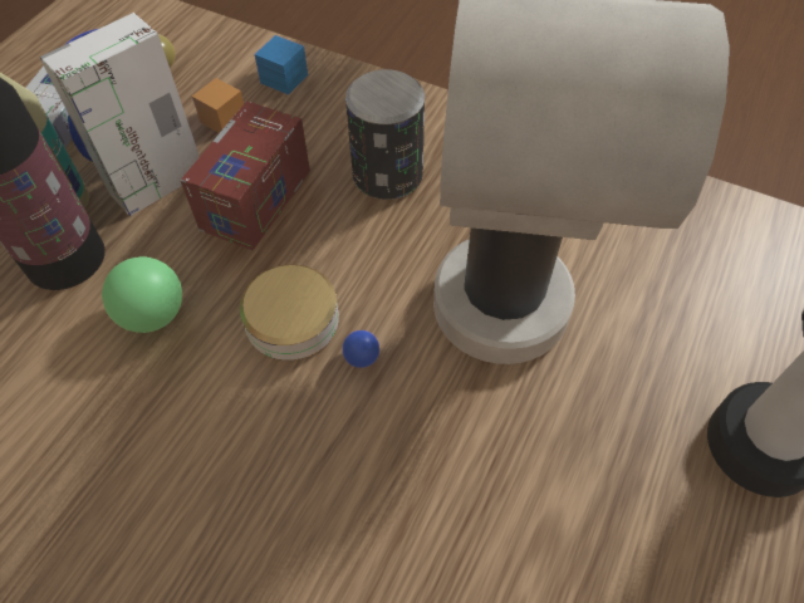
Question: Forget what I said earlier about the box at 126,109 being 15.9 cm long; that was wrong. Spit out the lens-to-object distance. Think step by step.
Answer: True size: about 17.3 cm
Opposite edges: (92, 33), (171, 191)
Apparent size = sqrt((171 - 92)^2 + (191 - 33)^2) = 177 px
Focal length: about 710 px
Distance = focal length * true size / apparent size = 710 * 17.3 / 177 = 69.4 cm
